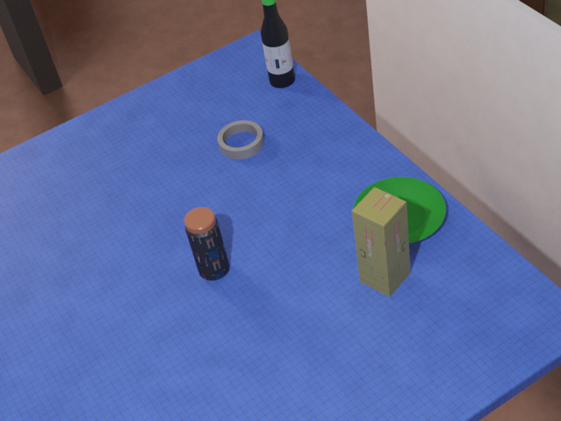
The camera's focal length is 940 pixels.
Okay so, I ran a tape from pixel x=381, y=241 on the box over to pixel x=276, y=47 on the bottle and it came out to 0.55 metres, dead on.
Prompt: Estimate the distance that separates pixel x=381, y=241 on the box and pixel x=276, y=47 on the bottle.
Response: 0.55 metres

